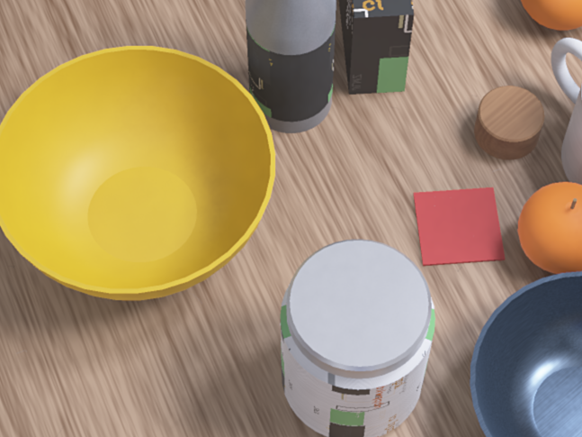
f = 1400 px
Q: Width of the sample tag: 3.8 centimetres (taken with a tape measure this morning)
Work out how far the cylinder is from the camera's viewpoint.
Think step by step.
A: Physical span ~ 4.5 cm
Endpoints: (476, 114), (541, 130)
Apparent span = sqrt((541 - 476)**2 + (130 - 114)**2) = 67 px
Distance = focal length * physical span / apparent span = 1400 * 4.5 / 67 = 94.0 cm
